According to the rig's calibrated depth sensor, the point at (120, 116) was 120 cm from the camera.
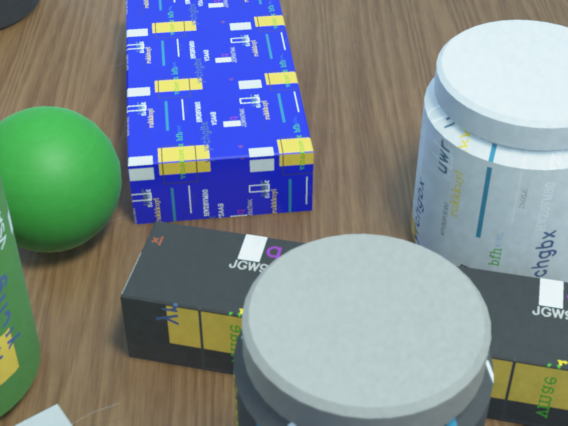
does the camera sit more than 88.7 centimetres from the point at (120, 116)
yep
